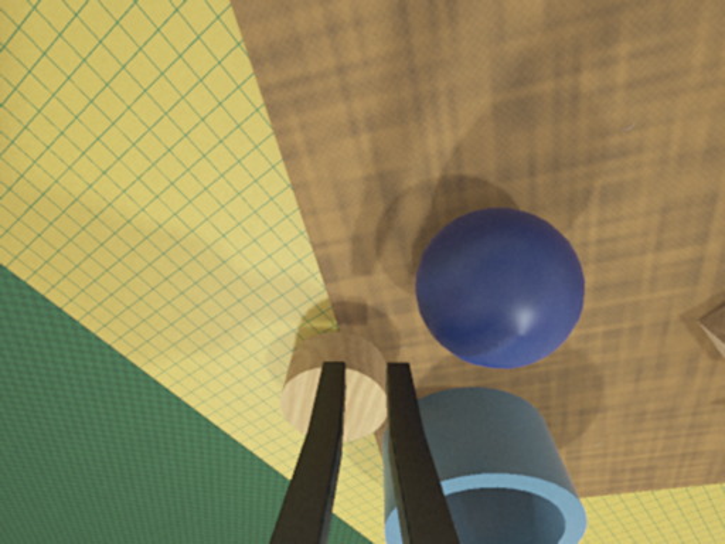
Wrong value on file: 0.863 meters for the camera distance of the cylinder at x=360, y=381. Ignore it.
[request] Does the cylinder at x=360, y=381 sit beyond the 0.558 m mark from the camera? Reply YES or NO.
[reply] NO.
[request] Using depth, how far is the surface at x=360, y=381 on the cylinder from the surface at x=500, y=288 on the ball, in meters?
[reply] About 0.084 m.
